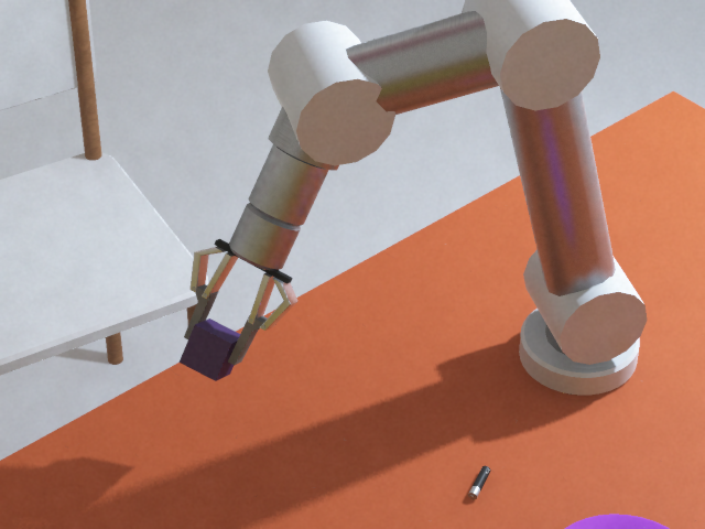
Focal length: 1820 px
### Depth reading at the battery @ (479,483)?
About 2 m

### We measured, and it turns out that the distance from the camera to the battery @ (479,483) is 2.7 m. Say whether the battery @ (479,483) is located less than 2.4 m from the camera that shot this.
No

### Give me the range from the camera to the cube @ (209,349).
About 2.7 m

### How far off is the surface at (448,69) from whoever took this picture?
About 2.5 m

